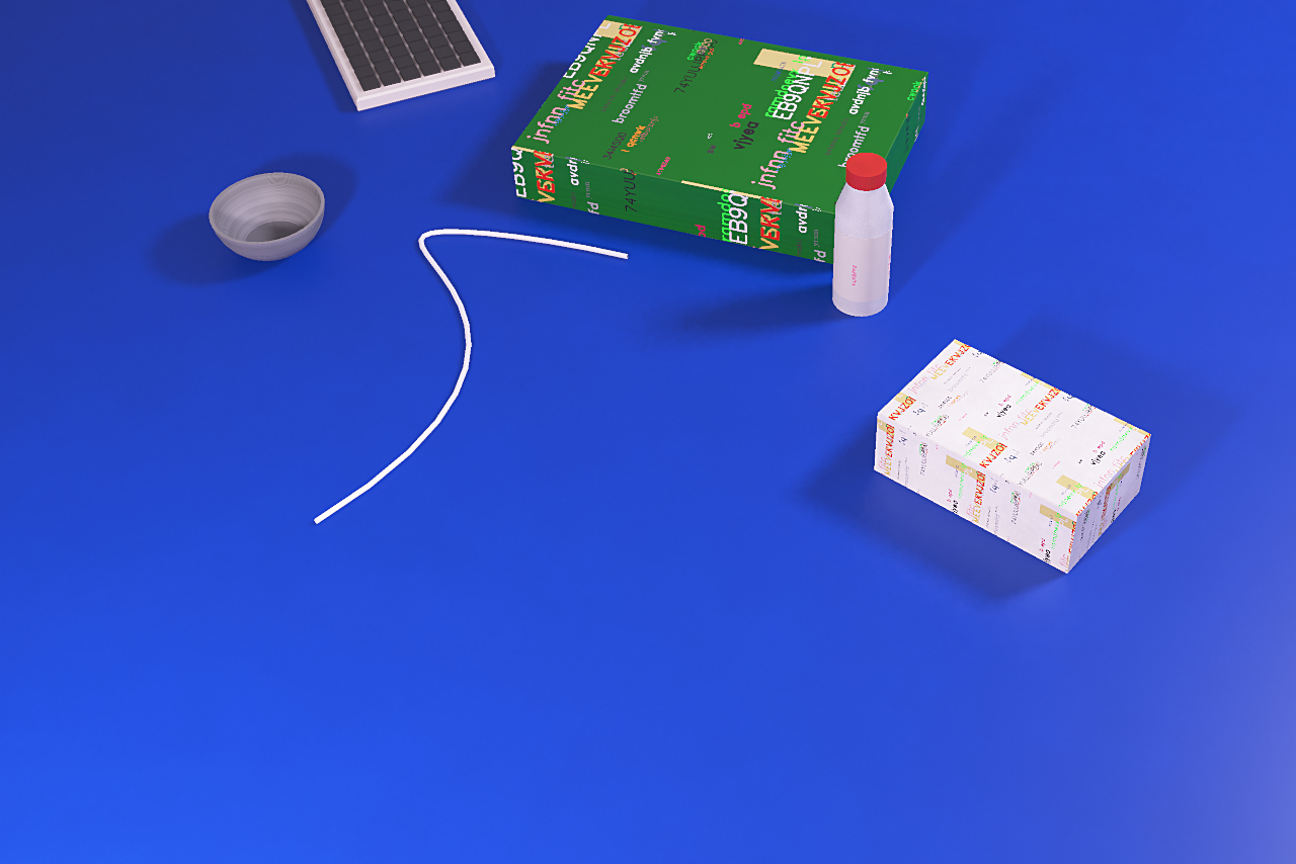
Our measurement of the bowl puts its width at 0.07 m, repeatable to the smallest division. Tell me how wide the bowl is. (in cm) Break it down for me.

Actual span: about 7.0 cm (given)
There's nothing to calculate: the width is 7.0 cm.
